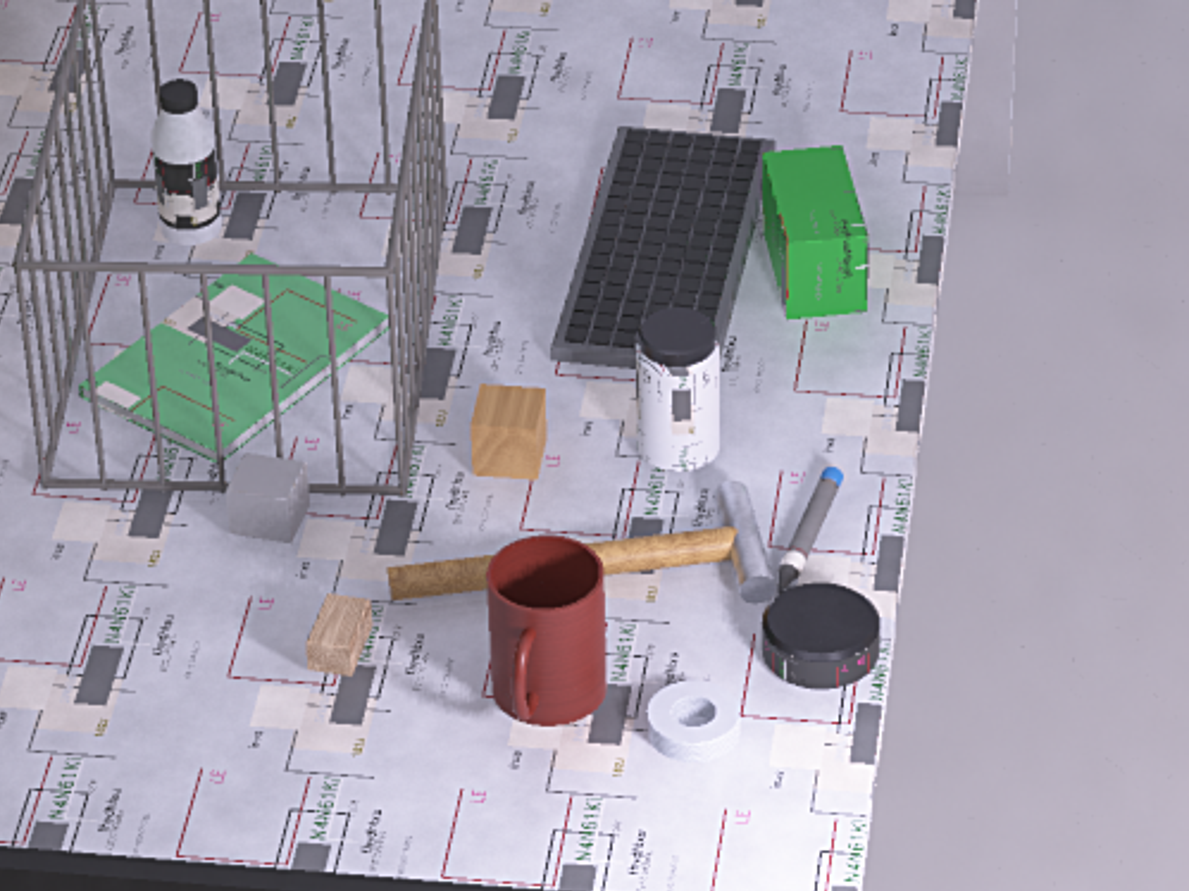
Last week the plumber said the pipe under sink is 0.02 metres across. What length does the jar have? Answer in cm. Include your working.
Distance ≈ 359.1 cm
Endpoints: (677, 308), (677, 470)
Apparent span = 470 - 308 = 162 px
Focal length ≈ 4800 px
True span = distance · apparent span / focal length = 359.1 · 162 / 4800 = 12.1 cm
